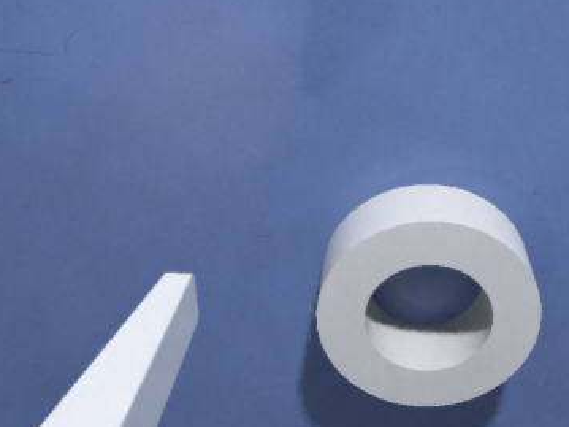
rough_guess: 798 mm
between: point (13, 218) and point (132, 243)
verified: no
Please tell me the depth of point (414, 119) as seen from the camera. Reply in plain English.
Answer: The depth is 184 mm.
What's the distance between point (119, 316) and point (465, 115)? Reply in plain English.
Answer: Roughly 111 mm.
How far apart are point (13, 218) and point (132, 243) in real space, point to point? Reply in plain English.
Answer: I'd say 31 mm.
